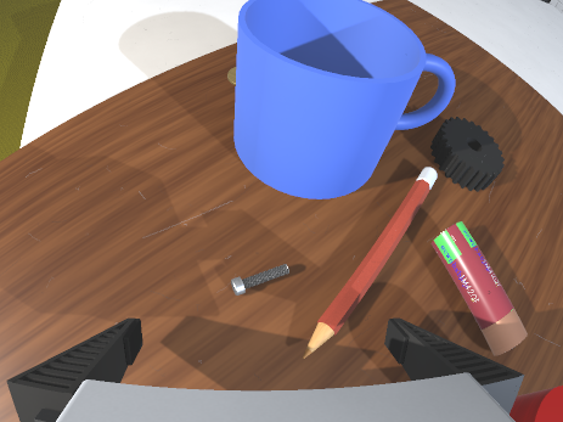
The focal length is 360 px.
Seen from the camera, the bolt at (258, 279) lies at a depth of 6.2 in.
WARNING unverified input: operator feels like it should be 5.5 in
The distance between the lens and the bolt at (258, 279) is 6.2 in.
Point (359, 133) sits 6 in from the camera.
